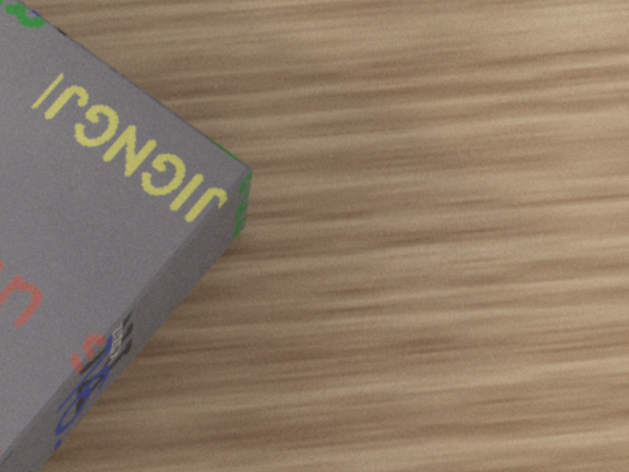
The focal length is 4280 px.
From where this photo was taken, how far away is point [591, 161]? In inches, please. Approximately 30.2 inches
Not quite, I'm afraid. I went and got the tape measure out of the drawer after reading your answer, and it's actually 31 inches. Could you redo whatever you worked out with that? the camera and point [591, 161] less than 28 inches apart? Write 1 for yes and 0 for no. 0
